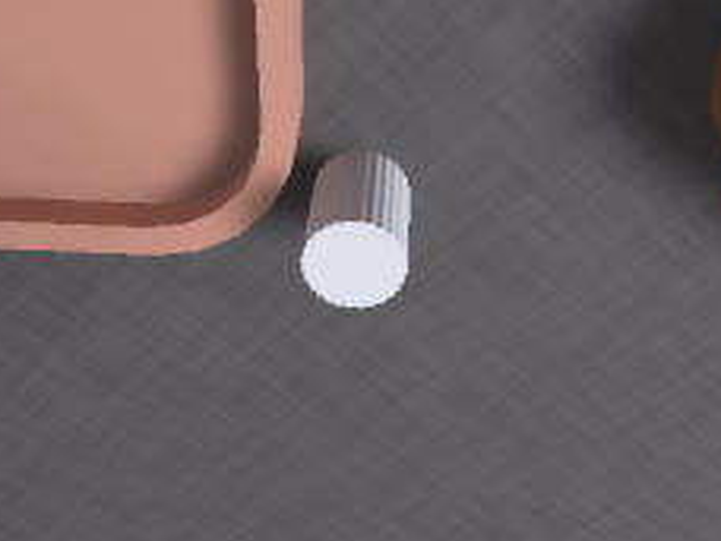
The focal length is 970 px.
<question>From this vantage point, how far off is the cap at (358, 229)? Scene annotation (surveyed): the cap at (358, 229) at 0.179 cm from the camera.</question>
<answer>0.179 cm can't be right. It looks like about 0.179 m.</answer>
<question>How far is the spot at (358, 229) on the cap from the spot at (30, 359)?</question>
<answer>0.103 m.</answer>
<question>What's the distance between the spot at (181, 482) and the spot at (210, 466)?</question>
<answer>0.01 m.</answer>
